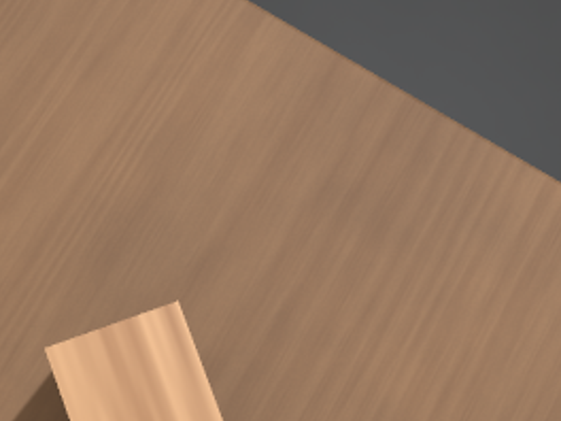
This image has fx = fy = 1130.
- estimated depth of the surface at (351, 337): 359 millimeters
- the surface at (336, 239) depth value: 367 millimeters
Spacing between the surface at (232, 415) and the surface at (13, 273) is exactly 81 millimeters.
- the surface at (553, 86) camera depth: 1324 millimeters
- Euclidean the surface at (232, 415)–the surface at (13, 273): 81 millimeters
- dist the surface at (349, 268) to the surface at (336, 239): 11 millimeters
